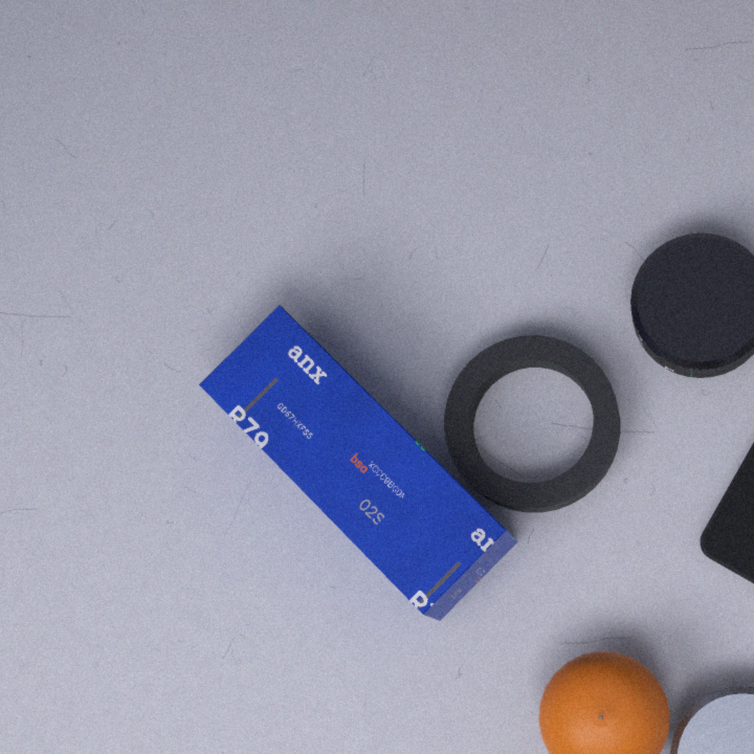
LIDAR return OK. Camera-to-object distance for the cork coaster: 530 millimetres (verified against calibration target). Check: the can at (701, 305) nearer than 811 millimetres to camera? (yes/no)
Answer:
No.
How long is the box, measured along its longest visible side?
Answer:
Approx. 201 millimetres.
